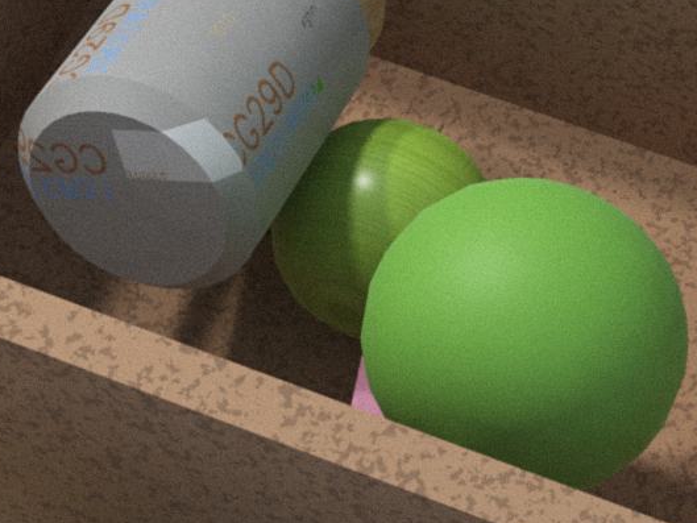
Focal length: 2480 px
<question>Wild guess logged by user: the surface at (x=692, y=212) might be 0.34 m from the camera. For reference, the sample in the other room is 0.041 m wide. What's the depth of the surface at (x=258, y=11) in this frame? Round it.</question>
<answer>0.61 m.</answer>
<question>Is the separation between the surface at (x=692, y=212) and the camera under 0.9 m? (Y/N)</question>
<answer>Y.</answer>
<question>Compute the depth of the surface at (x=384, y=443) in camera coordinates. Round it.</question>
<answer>0.52 m.</answer>
